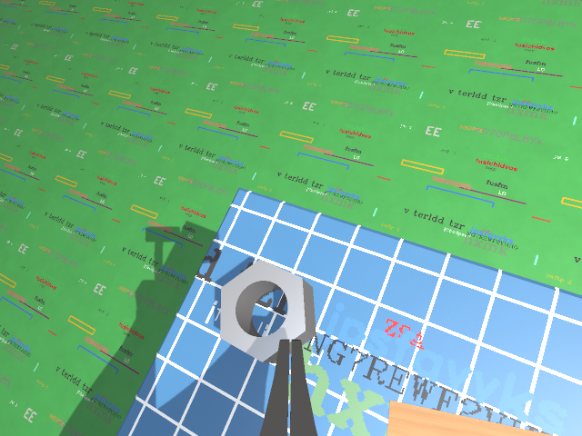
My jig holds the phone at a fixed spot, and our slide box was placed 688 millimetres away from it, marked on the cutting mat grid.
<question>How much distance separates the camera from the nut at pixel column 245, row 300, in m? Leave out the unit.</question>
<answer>0.183</answer>
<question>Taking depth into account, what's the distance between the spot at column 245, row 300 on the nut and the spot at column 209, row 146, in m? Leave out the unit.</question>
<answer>1.024</answer>
